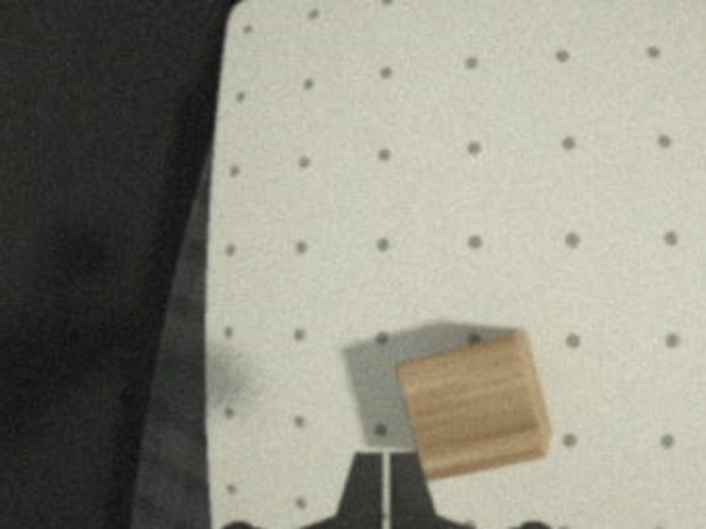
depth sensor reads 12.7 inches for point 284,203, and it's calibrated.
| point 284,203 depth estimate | 12.7 inches |
